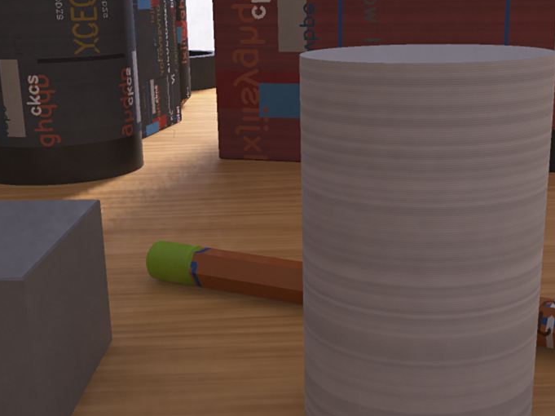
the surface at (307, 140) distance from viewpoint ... 5.1 inches
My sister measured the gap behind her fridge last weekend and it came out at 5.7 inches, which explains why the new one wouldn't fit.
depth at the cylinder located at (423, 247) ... 4.7 inches
